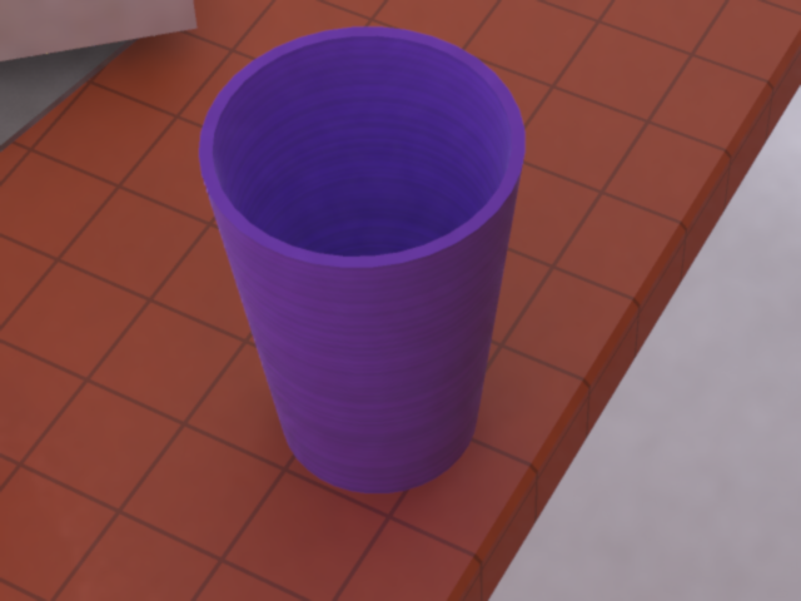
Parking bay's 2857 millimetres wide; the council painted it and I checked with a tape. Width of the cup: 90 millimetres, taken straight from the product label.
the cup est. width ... 90 millimetres.
